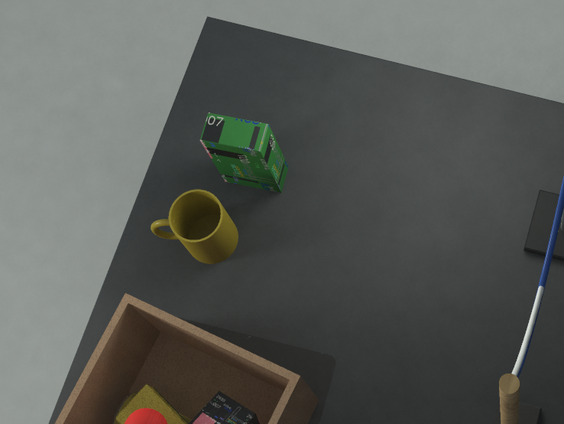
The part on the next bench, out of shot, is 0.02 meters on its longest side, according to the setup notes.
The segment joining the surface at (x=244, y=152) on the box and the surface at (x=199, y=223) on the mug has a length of 0.18 meters.
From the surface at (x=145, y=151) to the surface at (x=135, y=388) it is 0.9 meters.
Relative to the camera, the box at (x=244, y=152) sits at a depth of 1.75 meters.
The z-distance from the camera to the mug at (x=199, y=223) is 1.89 meters.
